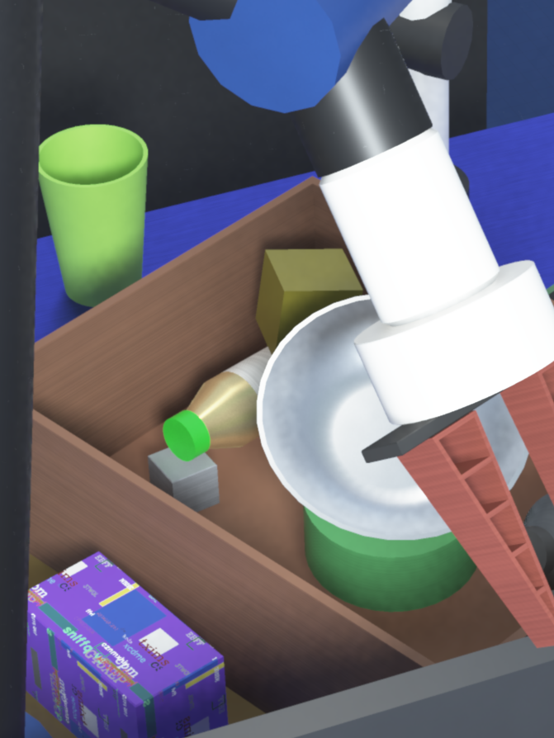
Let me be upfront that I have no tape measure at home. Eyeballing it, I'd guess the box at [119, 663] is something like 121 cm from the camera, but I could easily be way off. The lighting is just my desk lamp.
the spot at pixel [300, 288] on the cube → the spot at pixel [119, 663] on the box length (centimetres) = 31
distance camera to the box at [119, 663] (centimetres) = 160
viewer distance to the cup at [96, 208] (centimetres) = 194
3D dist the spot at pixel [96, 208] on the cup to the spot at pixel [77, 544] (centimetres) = 29
